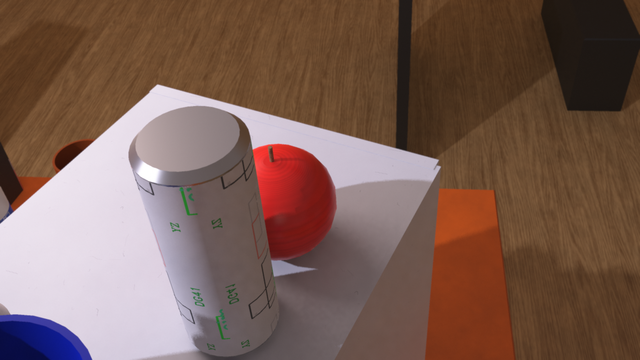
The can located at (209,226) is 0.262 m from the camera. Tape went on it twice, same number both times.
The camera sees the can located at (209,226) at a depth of 0.262 m.
